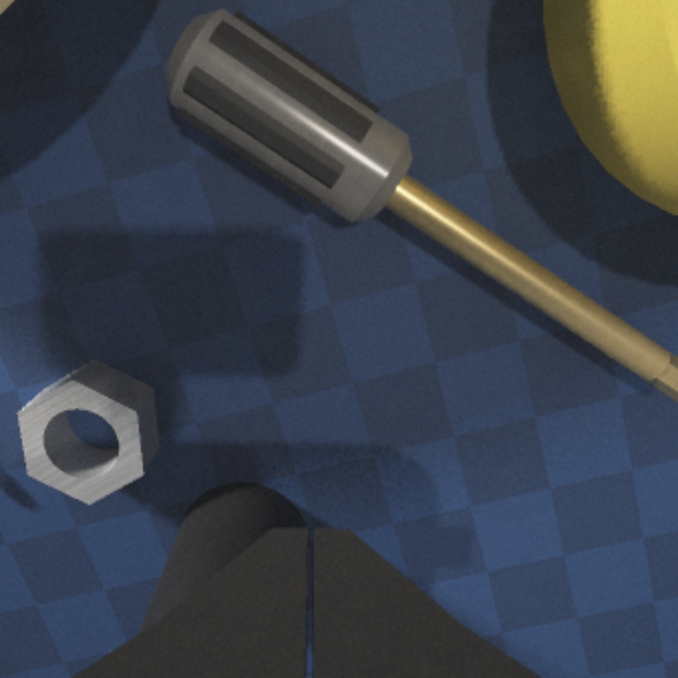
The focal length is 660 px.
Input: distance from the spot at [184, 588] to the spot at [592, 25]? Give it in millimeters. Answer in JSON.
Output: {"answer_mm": 120}
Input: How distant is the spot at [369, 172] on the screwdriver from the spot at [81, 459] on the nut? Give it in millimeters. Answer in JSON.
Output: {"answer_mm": 92}
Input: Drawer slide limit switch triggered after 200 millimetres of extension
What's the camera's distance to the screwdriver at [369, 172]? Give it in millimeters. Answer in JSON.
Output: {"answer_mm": 117}
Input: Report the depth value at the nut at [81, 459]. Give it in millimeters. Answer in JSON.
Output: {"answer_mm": 149}
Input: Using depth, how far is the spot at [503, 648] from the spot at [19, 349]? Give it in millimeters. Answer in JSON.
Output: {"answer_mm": 141}
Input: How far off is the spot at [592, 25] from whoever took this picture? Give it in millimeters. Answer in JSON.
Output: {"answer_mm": 107}
